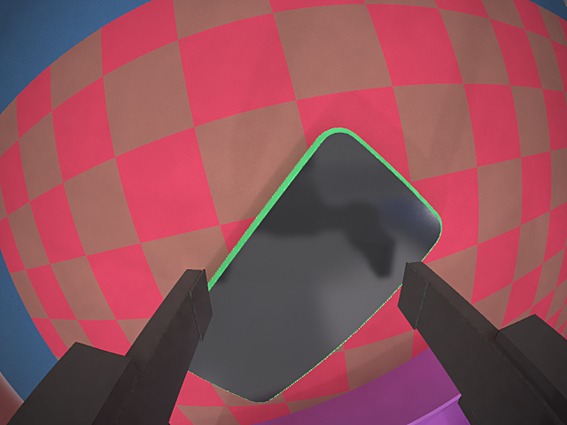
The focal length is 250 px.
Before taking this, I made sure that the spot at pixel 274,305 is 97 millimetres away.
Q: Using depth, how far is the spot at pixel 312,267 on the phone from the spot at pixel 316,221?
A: About 18 millimetres.
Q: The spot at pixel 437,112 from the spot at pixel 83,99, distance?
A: About 160 millimetres.
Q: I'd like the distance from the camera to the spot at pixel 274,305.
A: 97 millimetres.
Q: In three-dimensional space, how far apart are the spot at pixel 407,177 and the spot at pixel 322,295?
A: About 59 millimetres.
